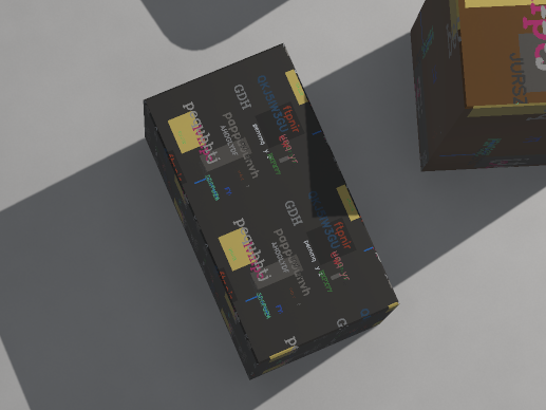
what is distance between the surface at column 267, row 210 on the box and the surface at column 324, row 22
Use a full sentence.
The straight-line distance between the surface at column 267, row 210 on the box and the surface at column 324, row 22 is 13.3 centimeters.
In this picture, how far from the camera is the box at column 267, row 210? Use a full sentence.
Relative to the camera, the box at column 267, row 210 sits at a depth of 80.6 centimeters.
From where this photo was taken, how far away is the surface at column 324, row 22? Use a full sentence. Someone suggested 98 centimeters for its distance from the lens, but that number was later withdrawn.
The distance from the camera to the surface at column 324, row 22 is 90.2 centimeters.
